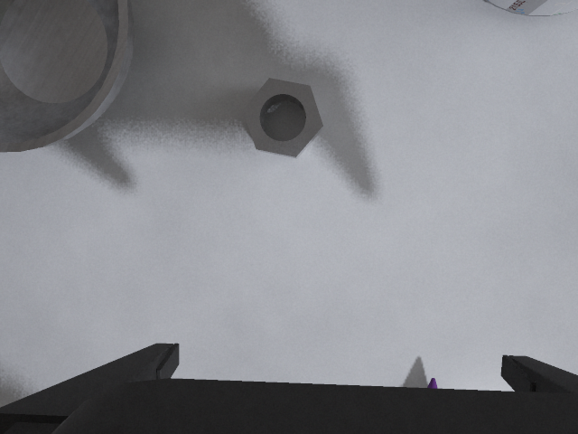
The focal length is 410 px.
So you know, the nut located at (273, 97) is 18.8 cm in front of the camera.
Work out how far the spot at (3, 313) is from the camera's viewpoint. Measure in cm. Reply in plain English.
That's 22.2 cm.
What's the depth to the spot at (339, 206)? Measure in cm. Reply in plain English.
20.6 cm.
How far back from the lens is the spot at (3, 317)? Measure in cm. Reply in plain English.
Depth: 22.2 cm.
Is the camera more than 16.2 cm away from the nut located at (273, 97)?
Yes
